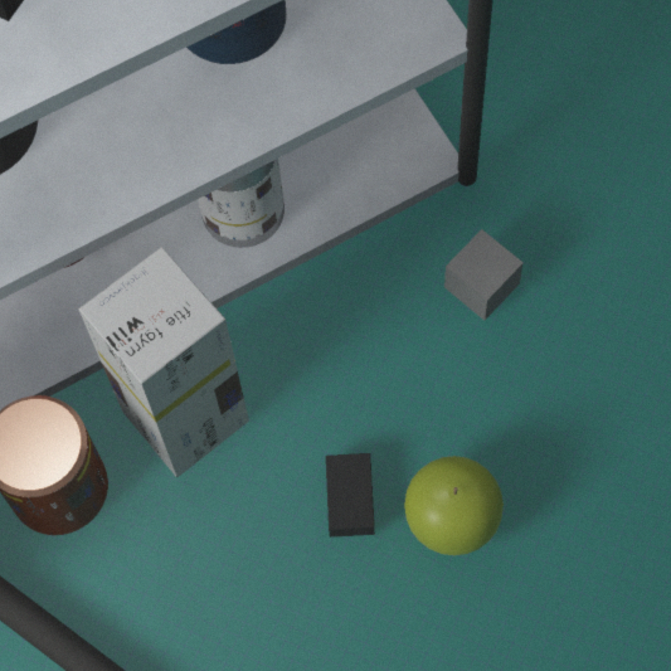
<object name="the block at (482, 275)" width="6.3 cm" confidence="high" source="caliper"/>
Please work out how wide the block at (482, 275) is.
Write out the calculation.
Real span = 6.3 cm, as given
So the width is 6.3 cm.
